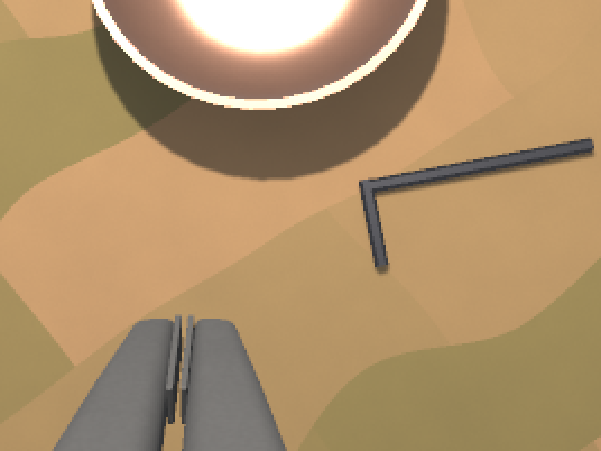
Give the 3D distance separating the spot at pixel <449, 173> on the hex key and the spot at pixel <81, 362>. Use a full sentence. Taking depth into account, the spot at pixel <449, 173> on the hex key and the spot at pixel <81, 362> are 13.9 cm apart.
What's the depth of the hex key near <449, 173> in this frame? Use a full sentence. The z-distance from the camera to the hex key near <449, 173> is 40.3 cm.
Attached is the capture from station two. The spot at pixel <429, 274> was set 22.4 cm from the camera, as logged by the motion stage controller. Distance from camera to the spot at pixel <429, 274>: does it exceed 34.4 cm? No
